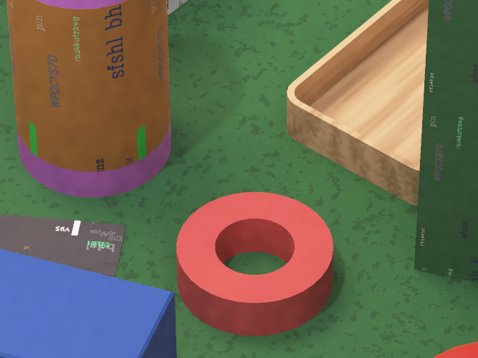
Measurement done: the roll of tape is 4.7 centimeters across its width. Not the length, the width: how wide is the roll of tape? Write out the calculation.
Actual size = 4.7 cm, as given
So the width is 4.7 cm.
